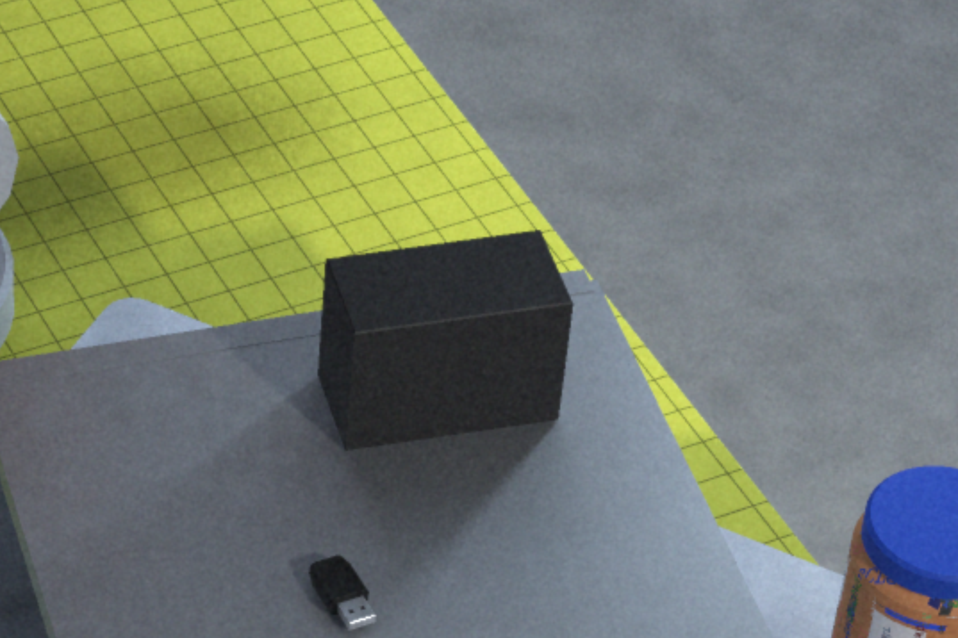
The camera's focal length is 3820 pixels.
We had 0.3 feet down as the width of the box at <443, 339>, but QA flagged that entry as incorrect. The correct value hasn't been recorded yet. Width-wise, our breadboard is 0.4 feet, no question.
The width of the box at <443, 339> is 0.4 feet.
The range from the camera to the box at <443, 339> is 5.3 feet.
